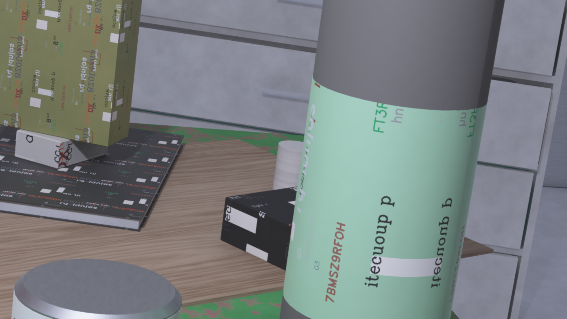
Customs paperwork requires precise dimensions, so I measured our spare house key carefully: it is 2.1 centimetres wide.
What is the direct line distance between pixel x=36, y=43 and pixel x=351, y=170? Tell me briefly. 38.5 centimetres
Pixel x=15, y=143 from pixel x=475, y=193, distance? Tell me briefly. Estimated: 153.2 centimetres.
